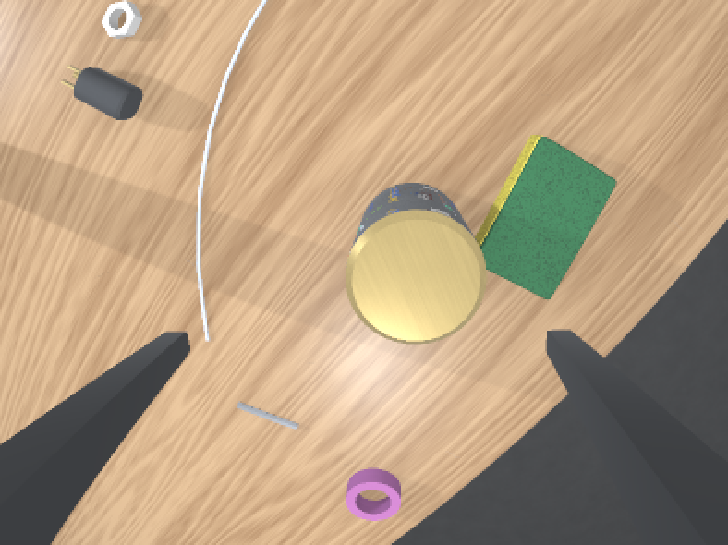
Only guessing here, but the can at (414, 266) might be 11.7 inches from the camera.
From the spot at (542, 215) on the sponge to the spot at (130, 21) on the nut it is 12.8 inches.
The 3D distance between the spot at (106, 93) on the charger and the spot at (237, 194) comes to 4.9 inches.
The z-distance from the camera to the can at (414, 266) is 10 inches.
